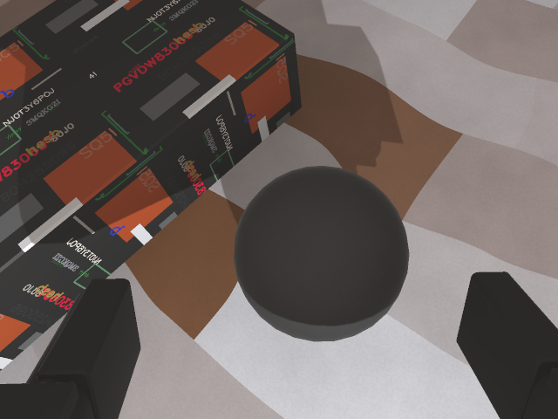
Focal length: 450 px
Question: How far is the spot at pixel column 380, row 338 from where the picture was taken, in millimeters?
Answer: About 162 mm.

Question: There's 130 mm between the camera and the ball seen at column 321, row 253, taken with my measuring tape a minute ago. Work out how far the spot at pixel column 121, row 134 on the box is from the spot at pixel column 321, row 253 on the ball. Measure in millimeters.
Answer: Straight line: 93 mm.

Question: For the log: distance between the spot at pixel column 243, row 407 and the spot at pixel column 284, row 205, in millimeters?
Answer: It comes to 83 mm.

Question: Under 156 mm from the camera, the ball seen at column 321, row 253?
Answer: yes

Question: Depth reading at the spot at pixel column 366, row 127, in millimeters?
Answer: The depth is 219 mm.

